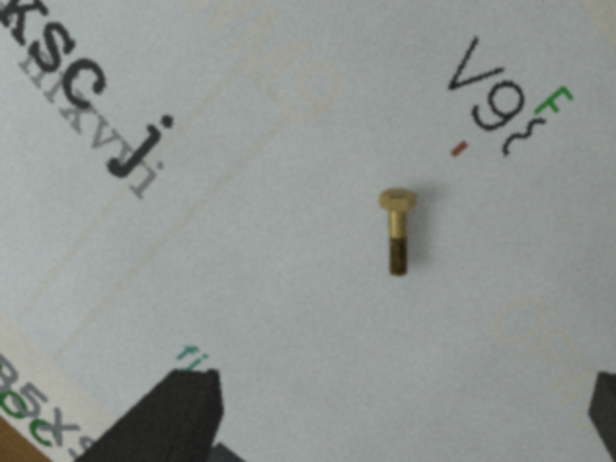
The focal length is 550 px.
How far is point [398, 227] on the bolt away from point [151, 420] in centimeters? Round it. 10
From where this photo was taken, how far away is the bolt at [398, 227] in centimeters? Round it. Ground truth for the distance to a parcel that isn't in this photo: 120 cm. 16
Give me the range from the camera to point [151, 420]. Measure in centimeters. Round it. 9
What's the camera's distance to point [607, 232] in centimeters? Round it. 16
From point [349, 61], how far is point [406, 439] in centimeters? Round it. 14
